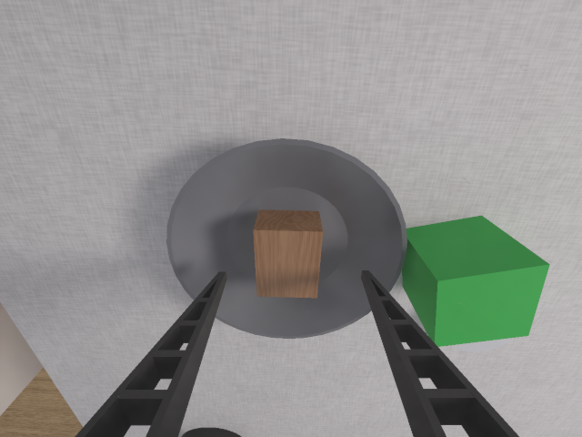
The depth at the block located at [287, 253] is 16 centimetres.
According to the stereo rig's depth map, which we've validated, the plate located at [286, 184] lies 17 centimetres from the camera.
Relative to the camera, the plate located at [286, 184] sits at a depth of 17 centimetres.
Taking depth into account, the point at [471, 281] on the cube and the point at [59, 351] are 37 centimetres apart.
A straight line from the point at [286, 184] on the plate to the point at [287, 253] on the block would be 4 centimetres long.
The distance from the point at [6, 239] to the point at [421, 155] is 31 centimetres.
